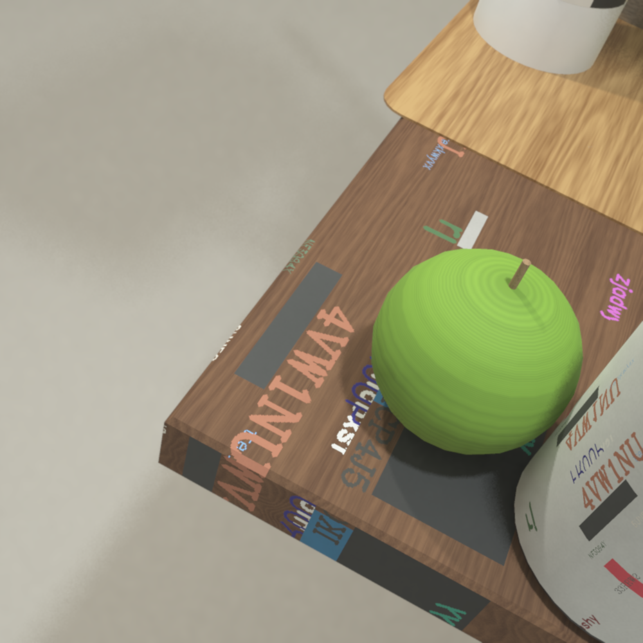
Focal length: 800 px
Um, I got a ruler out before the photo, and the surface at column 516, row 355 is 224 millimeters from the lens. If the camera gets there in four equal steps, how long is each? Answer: That comes to 56 millimeters.
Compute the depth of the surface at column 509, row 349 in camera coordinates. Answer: The camera is 224 millimeters from the surface at column 509, row 349.
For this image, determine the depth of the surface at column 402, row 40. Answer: The depth is 1874 millimeters.
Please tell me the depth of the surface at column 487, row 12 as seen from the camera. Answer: 453 millimeters.
